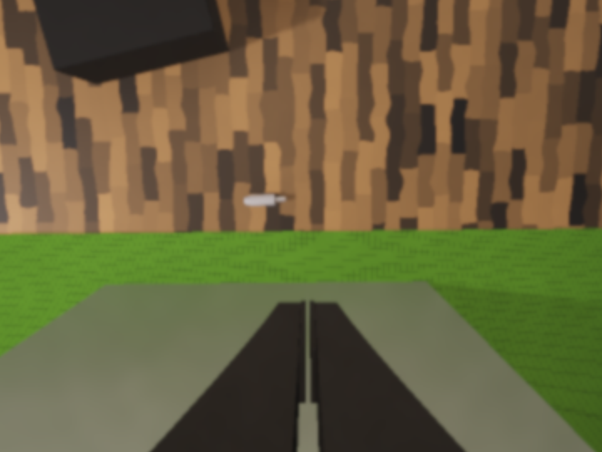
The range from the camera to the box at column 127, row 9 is 315 mm.
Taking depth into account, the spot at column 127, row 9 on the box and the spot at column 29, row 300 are 1318 mm apart.
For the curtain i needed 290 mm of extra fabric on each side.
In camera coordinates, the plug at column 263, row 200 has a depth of 401 mm.
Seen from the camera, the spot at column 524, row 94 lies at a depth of 396 mm.
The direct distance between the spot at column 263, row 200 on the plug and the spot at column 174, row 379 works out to 517 mm.
